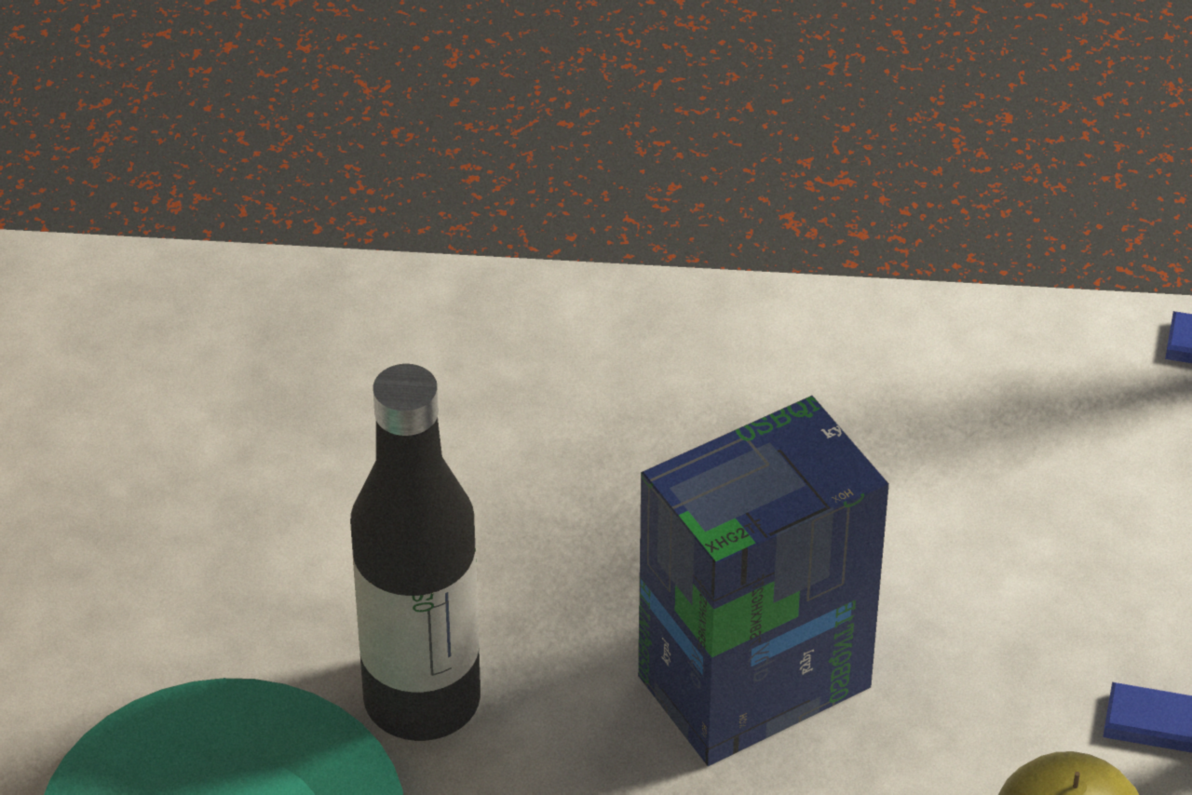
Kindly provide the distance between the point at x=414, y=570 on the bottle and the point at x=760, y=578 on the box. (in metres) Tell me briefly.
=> 0.17 m or so.
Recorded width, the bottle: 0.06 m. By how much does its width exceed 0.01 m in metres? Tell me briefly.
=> That comes to 0.05 m.
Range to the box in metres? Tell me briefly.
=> 1.81 m from the camera.
